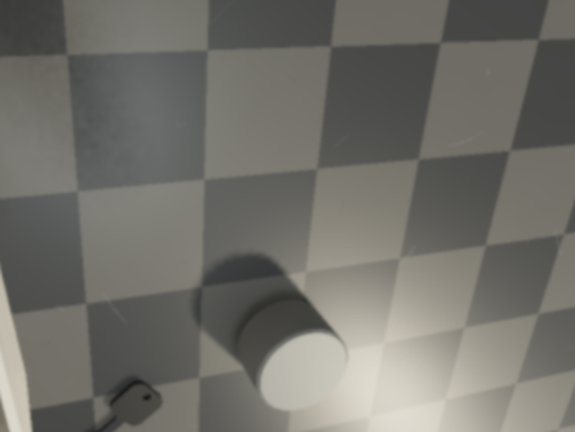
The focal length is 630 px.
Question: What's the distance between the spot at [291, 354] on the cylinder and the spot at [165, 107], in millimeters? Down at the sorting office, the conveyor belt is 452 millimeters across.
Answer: 120 millimeters

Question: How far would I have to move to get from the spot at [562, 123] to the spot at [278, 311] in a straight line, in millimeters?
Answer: 165 millimeters

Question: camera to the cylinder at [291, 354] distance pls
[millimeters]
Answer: 277 millimeters

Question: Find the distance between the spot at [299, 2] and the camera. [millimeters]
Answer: 242 millimeters

